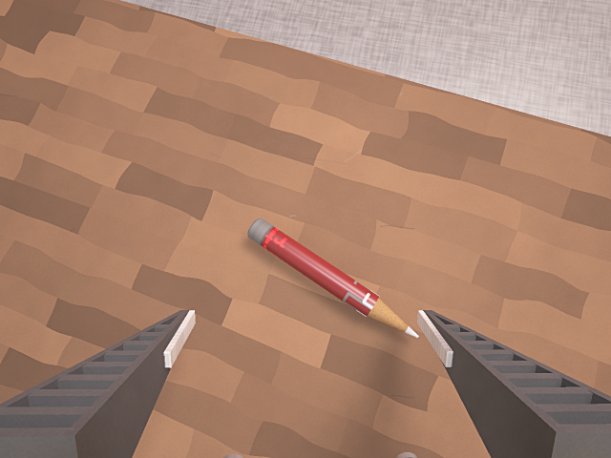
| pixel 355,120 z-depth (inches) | 8.5 |
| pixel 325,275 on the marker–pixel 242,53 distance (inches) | 5.6 |
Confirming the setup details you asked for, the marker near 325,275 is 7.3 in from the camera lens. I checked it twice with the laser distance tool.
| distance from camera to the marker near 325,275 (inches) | 7.3 |
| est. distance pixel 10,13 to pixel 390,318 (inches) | 12 |
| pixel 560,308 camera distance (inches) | 7.3 |
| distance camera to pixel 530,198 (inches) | 7.8 |
